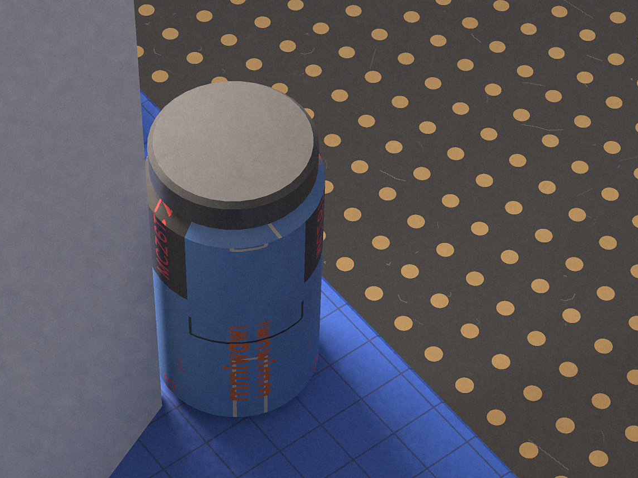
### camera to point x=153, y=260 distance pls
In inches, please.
28.7 in

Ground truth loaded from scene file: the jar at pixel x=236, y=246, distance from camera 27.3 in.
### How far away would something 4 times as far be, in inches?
109.2 in

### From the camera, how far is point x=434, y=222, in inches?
75.2 in

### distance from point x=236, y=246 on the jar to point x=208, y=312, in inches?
1.6 in

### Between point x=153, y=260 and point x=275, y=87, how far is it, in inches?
51.2 in

